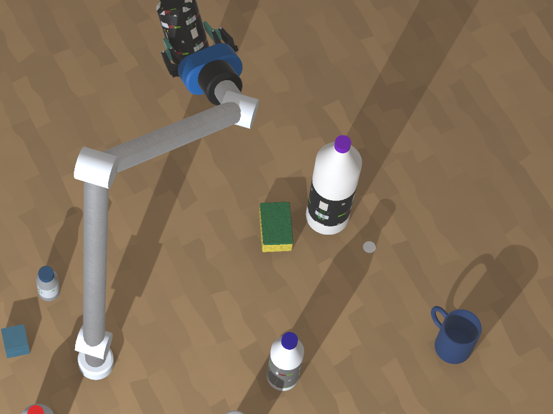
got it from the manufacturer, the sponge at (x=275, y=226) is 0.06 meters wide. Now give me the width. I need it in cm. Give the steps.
Actual size = 6.0 cm (as stated)
No estimate is needed, so the answer is 6.0 cm.
